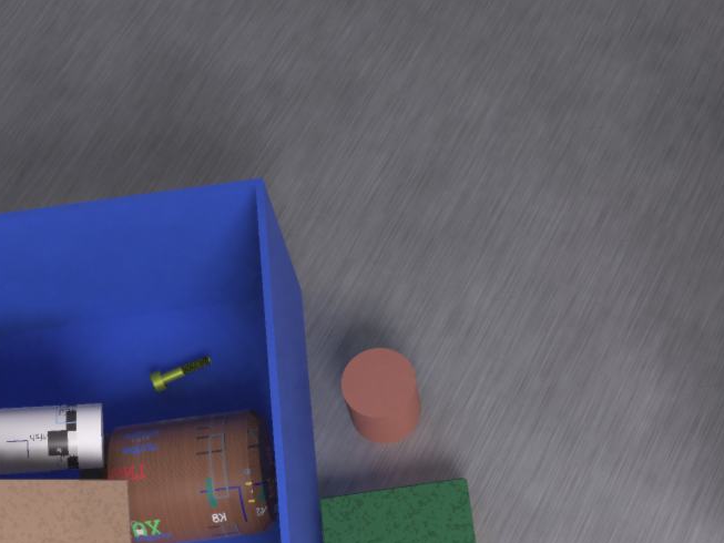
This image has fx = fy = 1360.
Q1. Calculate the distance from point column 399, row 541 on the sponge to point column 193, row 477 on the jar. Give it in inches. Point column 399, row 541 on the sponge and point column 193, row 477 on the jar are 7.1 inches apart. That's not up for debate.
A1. 7.1 inches

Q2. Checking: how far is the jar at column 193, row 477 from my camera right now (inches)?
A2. 44.3 inches

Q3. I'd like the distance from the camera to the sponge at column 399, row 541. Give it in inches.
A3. 45 inches

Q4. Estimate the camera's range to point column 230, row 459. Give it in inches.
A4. 44.4 inches

